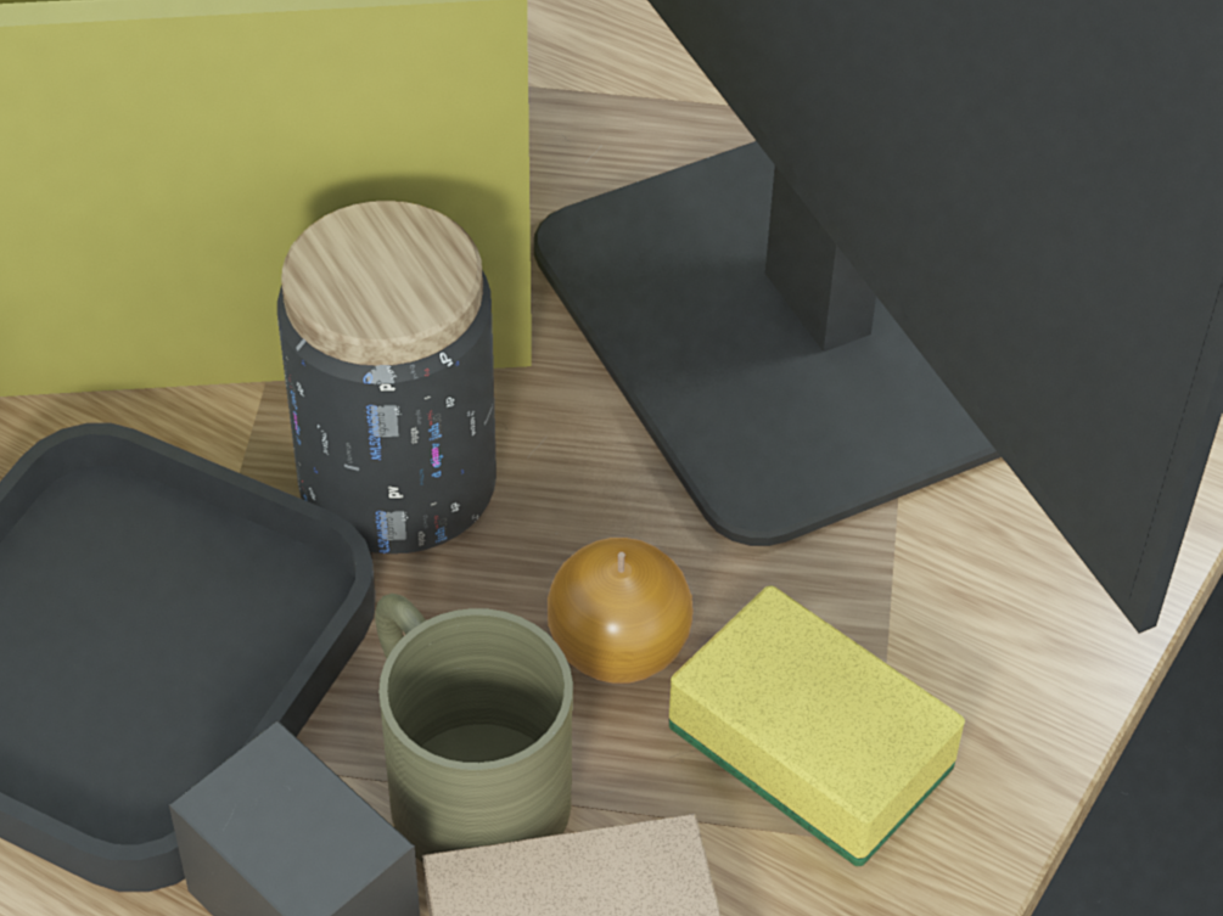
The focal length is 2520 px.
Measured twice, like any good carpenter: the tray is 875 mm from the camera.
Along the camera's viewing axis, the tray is 875 mm out.
